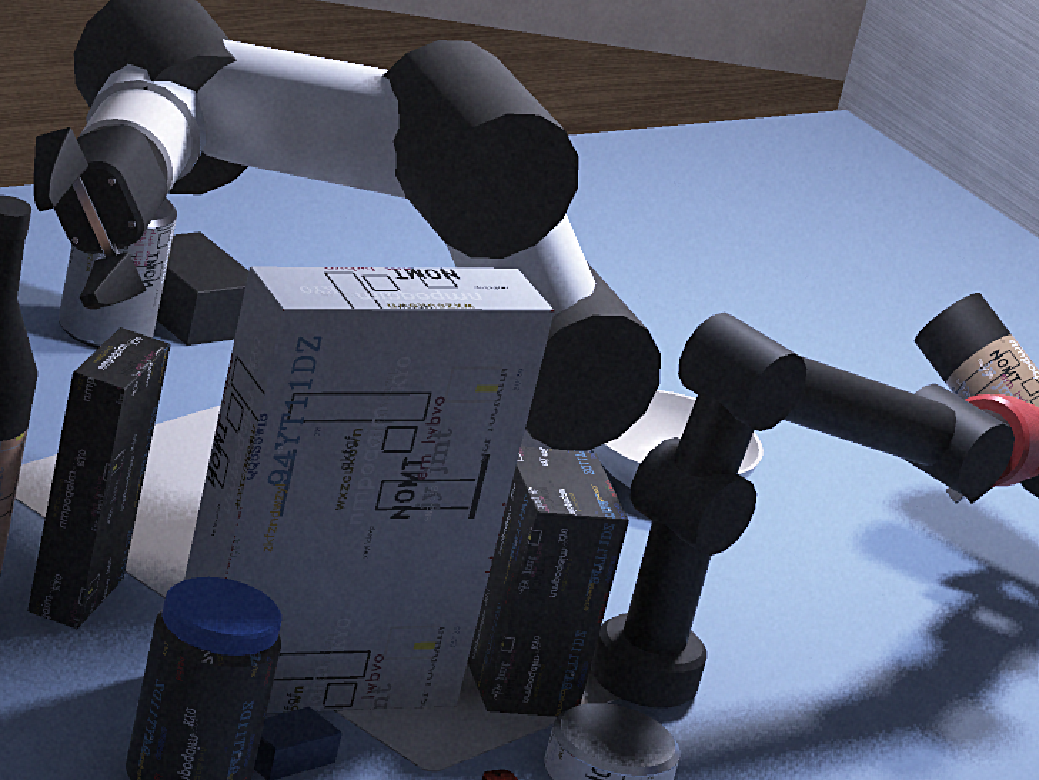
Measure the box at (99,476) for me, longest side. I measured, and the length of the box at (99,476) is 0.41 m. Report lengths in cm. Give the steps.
True size ~ 41.0 cm, as given
So the length is 41.0 cm.
